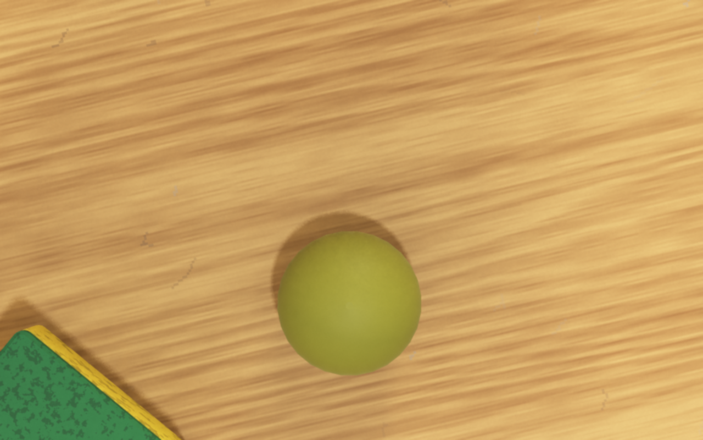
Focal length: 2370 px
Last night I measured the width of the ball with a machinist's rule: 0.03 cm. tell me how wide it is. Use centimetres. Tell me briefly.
0.03 cm can't be right. It looks like about 3.9 cm.

